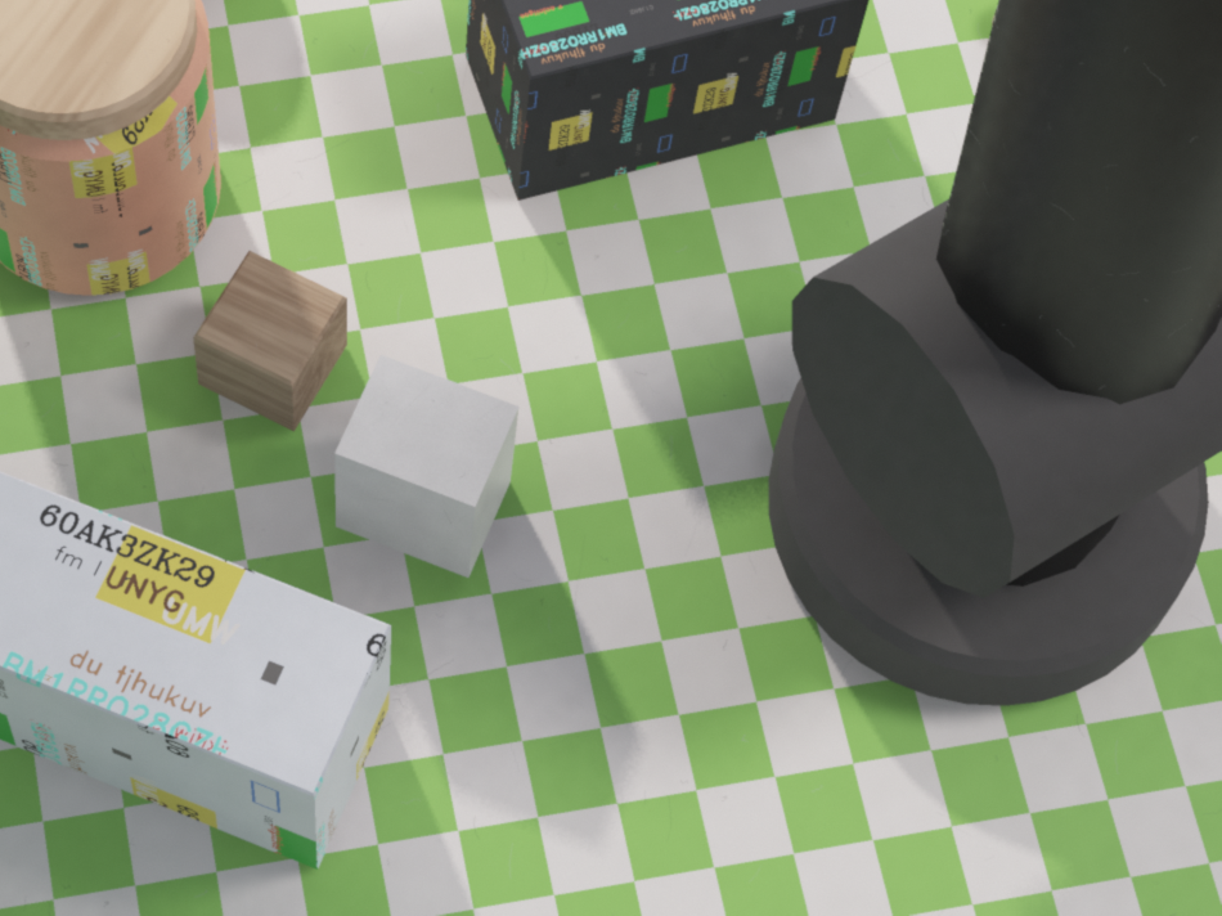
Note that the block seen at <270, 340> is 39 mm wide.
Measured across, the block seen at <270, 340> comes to 39 mm.
